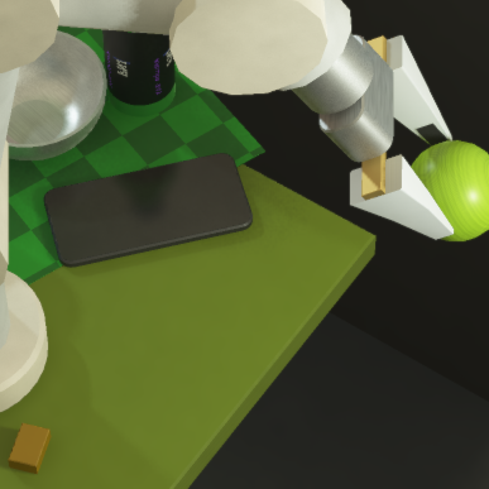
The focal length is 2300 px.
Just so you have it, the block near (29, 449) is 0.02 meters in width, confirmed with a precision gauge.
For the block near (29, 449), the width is 0.02 meters.
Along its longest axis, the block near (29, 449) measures 0.03 meters.
